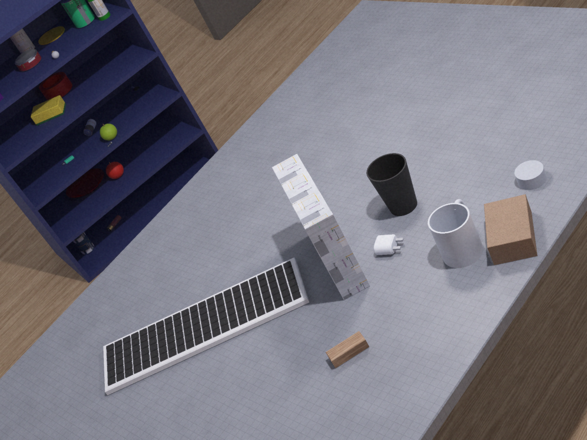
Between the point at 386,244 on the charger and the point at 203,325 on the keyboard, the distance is 1.3 feet.
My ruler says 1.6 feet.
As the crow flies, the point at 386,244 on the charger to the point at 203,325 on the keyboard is 1.6 feet.
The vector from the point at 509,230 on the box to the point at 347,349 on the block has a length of 1.4 feet.
